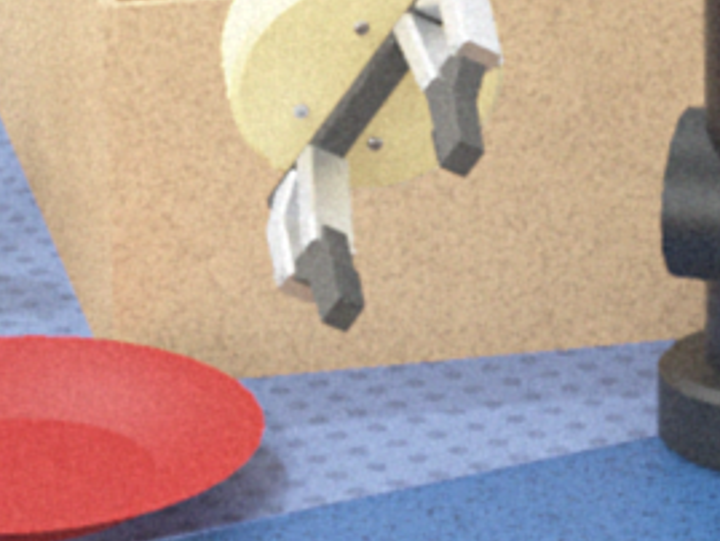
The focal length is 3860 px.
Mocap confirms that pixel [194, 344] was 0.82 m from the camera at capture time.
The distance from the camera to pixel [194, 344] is 0.82 m.
